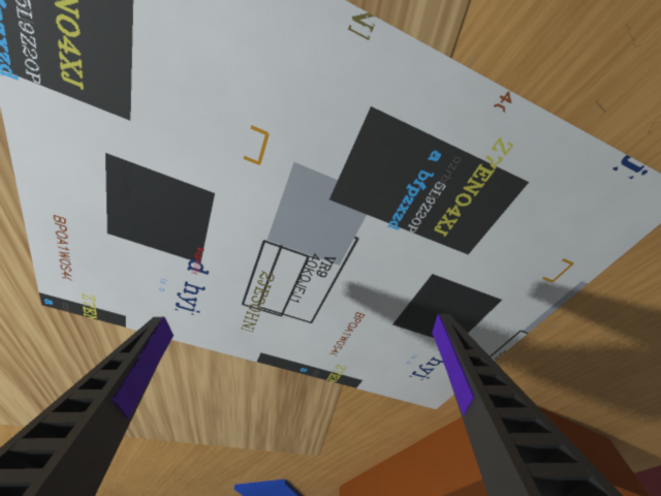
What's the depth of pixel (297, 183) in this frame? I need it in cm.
approx. 13.4 centimetres
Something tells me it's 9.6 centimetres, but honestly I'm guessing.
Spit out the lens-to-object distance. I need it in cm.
approx. 13.4 centimetres
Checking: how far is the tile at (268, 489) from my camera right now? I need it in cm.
approx. 33.9 centimetres
